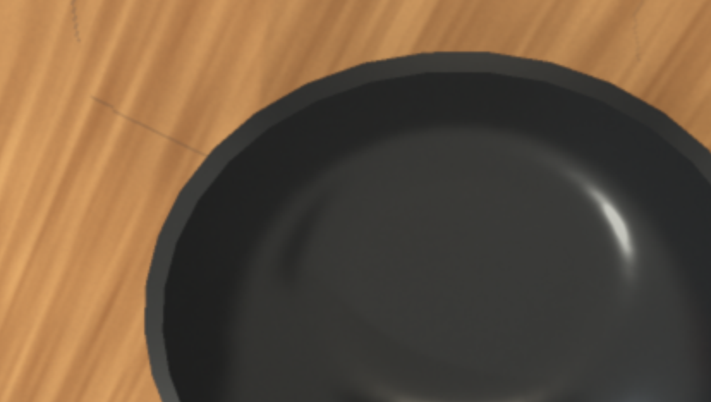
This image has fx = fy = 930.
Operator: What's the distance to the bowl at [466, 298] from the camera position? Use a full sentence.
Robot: Relative to the camera, the bowl at [466, 298] sits at a depth of 17.3 cm.
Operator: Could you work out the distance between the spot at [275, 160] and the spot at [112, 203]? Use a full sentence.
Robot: Measured in 3D, the distance from the spot at [275, 160] to the spot at [112, 203] is 4.1 cm.
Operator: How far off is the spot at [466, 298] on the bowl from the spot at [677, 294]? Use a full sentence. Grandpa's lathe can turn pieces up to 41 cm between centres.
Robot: The Euclidean distance from the spot at [466, 298] on the bowl to the spot at [677, 294] measures 3.8 cm.
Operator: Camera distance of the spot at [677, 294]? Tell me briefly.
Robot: The depth of the spot at [677, 294] is 16 cm.
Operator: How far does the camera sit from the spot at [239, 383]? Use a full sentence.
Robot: The distance between the lens and the spot at [239, 383] is 17.3 cm.
